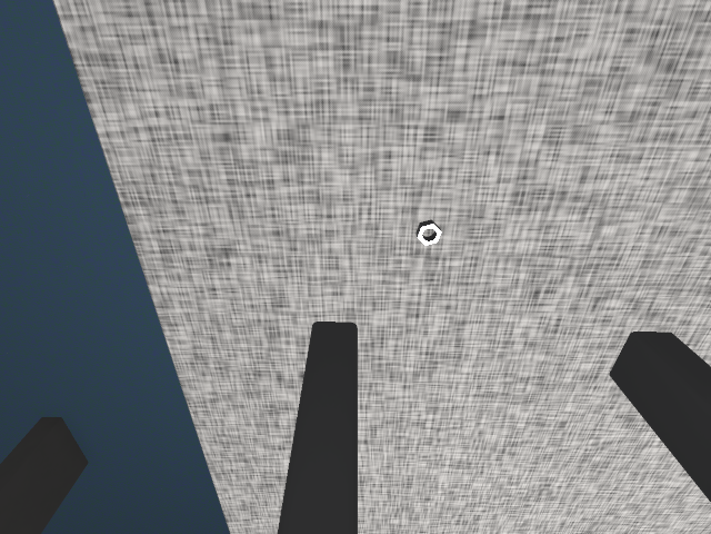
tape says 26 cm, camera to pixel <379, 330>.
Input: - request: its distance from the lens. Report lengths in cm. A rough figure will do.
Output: 26 cm
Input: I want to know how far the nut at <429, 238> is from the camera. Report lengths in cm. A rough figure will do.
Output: About 22 cm
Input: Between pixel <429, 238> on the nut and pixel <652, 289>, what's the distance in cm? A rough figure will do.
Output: About 16 cm
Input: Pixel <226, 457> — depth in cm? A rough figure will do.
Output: About 33 cm
